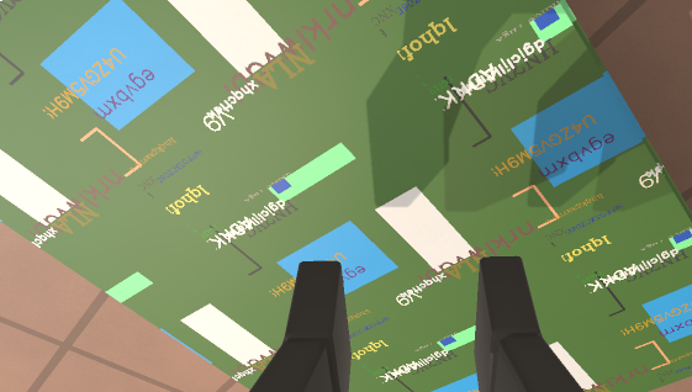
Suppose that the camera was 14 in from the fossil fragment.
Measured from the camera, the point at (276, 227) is 5.4 in away.
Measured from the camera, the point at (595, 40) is 5.1 in away.
